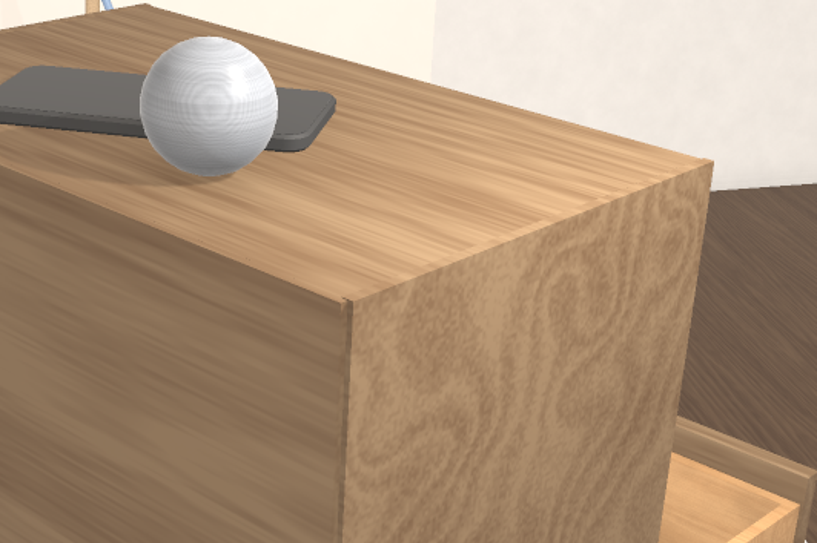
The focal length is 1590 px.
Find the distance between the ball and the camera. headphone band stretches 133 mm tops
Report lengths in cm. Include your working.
Actual size ≈ 5.6 cm
Edges: (140, 106), (277, 106)
Size in pixels = 277 − 140 = 137 px
Depth = focal length × actual size ÷ size in pixels = 1590 × 5.6 ÷ 137 = 65.0 cm
